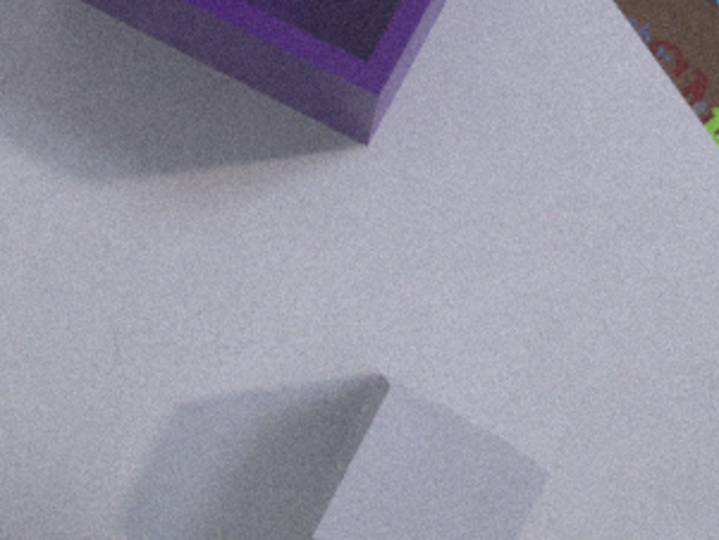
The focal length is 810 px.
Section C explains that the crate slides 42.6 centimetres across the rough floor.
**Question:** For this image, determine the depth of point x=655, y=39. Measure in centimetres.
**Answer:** About 20.5 centimetres from the camera.

